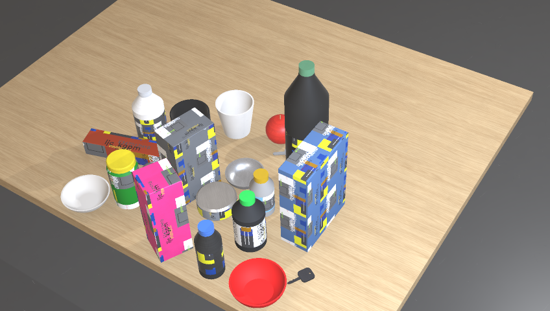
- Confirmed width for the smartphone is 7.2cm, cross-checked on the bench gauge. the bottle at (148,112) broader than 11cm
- no
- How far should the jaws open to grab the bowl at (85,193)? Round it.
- about 10cm
